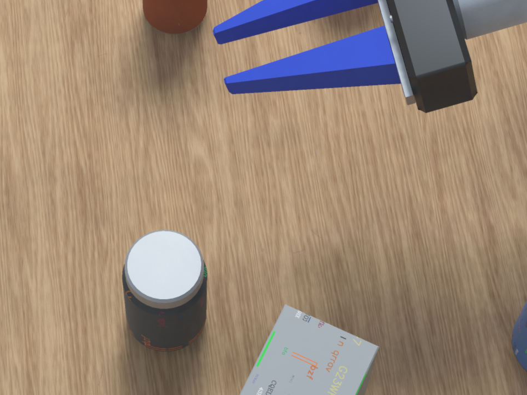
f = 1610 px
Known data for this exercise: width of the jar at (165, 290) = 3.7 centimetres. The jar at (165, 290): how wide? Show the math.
Actual size ≈ 3.7 cm (as stated)
Answer: 3.7 cm
